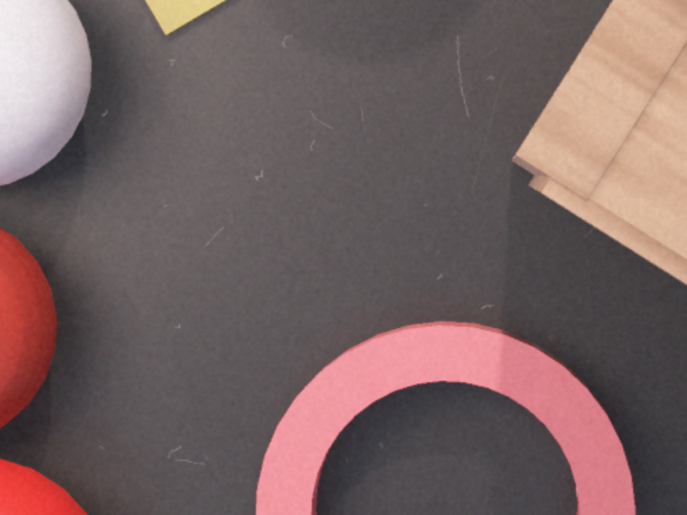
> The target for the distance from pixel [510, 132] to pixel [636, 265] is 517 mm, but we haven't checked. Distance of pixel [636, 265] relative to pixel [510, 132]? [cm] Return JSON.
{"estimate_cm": 5.3}
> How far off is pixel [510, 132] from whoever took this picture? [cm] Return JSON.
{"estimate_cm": 90.4}
